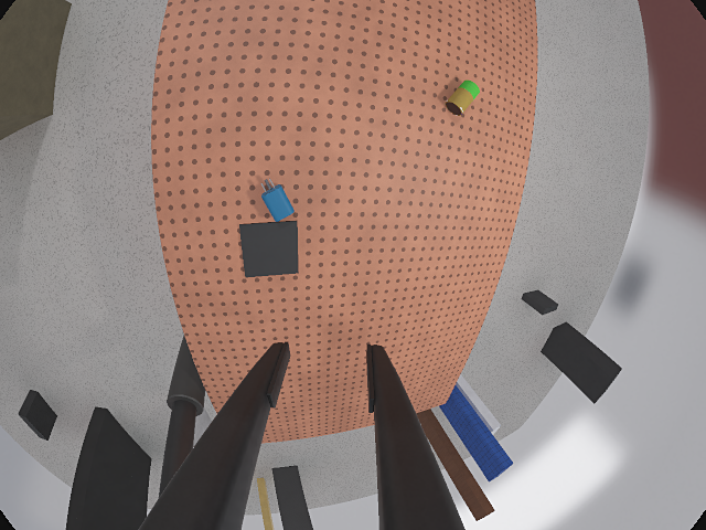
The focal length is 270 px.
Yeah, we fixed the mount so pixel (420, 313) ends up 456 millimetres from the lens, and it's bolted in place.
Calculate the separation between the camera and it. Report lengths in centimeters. 45.6 cm
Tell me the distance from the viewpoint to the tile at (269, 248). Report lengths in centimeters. approx. 32.2 cm
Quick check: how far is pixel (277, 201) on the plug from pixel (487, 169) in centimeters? approx. 32 cm
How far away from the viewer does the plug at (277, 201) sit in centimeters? approx. 27.9 cm
